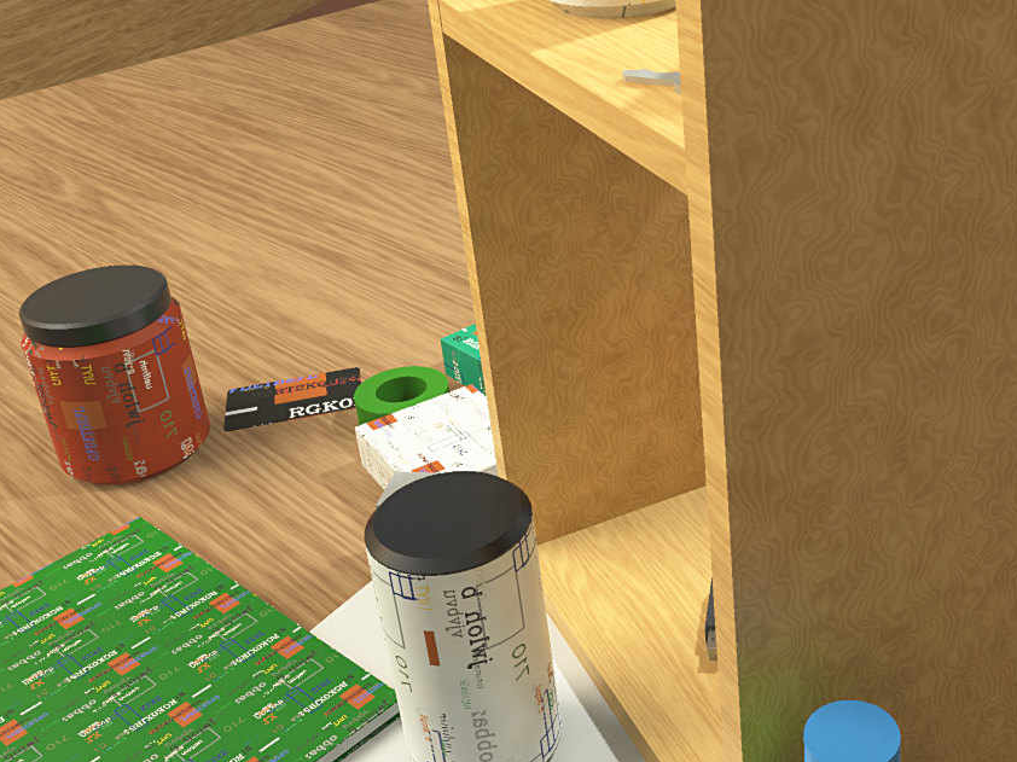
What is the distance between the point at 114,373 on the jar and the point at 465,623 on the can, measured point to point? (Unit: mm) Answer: 348
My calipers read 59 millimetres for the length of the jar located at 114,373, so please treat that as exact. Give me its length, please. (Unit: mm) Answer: 59
